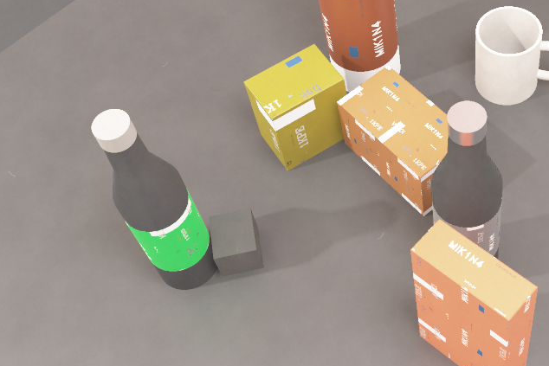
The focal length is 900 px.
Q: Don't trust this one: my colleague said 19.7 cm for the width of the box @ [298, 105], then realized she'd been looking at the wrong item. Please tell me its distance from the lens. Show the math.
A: True size ≈ 10.1 cm
Edge pixels: (260, 129), (344, 84)
Apparent size = √((344 − 260)² + (129 − 84)²) = 95 px
Distance = focal length × true size ÷ apparent size = 900 × 10.1 ÷ 95 = 95.7 cm
